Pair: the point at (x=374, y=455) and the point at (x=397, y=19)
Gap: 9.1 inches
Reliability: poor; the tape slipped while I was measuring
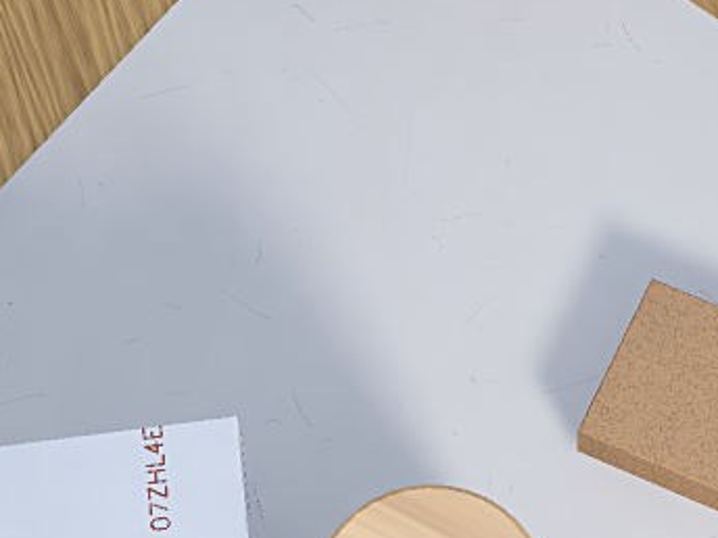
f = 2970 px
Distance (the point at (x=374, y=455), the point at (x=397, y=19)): 7.1 inches
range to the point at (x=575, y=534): 41.7 inches
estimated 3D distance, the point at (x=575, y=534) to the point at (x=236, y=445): 5.8 inches
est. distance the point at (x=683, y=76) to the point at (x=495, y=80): 2.8 inches
